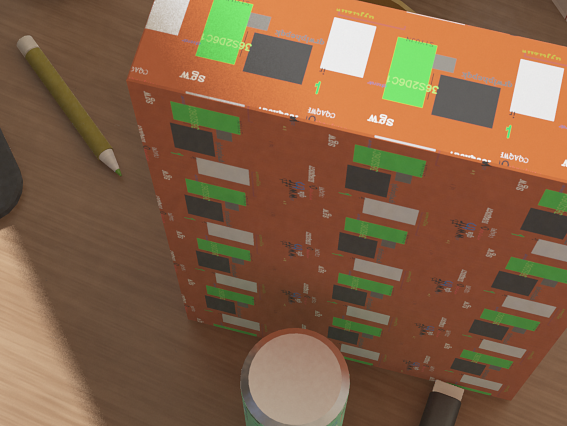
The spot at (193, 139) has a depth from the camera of 0.47 m.
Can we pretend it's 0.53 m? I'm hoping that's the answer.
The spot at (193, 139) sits 0.47 m from the camera.
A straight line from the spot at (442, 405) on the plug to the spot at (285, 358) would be 0.15 m long.
